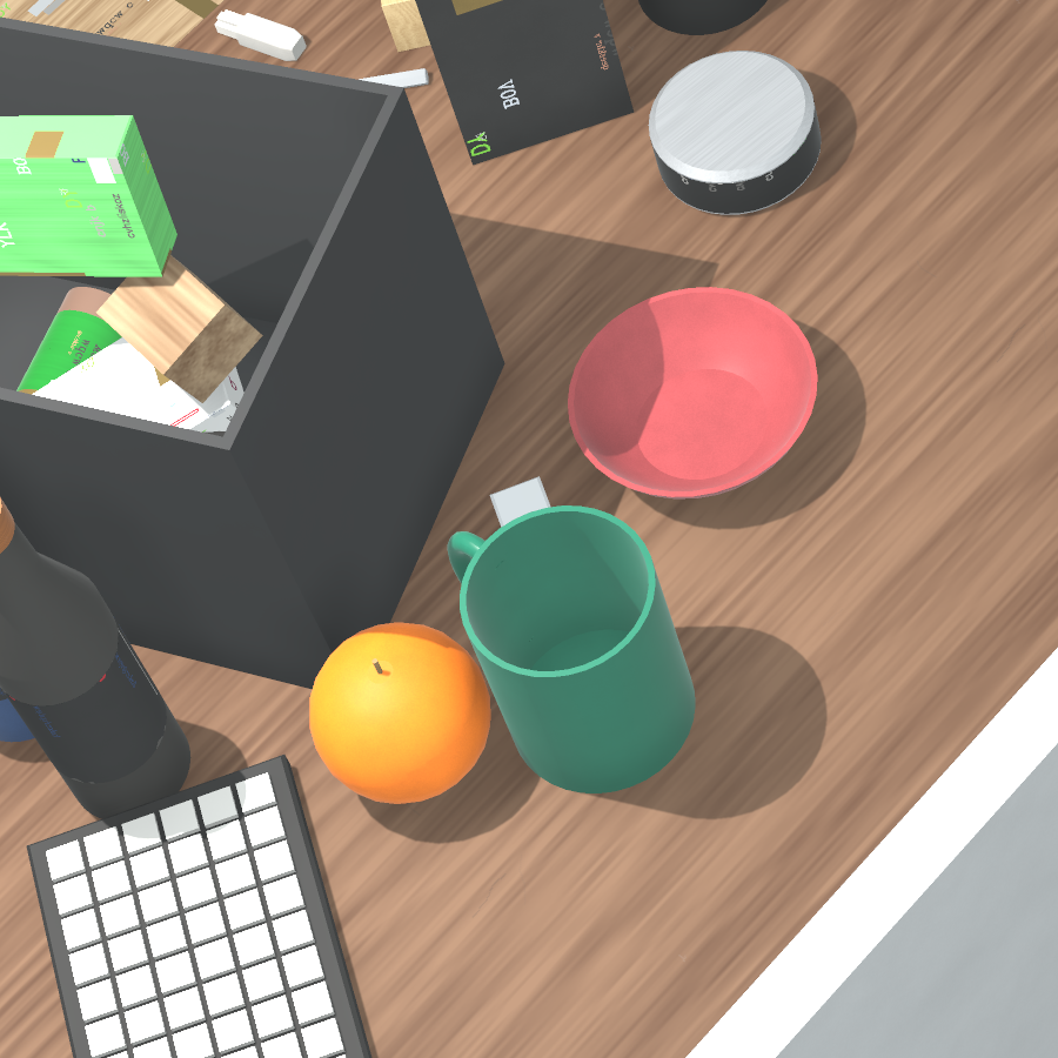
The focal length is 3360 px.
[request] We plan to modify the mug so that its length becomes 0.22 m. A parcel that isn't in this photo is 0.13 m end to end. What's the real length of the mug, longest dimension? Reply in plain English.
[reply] It's about 0.14 m long.
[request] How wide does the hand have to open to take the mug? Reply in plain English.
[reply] I'd say 0.09 m.
